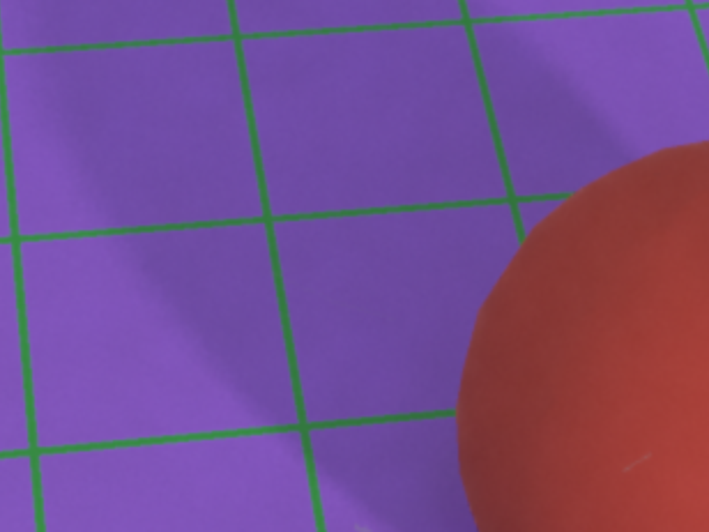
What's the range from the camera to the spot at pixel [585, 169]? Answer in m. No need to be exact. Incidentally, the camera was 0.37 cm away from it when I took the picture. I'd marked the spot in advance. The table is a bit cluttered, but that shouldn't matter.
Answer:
About 0.37 m, going by the photo. Is 0.37 cm a typo?
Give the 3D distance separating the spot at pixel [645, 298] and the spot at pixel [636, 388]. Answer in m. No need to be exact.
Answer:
roughly 0.01 m
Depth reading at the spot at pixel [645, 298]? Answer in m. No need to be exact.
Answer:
roughly 0.27 m
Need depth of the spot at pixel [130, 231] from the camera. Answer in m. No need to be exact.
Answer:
roughly 0.36 m
